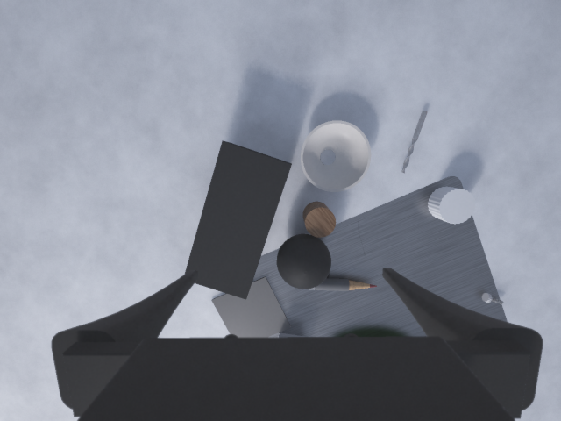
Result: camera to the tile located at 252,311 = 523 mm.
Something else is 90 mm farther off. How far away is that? 613 mm.
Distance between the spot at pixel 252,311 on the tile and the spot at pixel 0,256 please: ~489 mm.
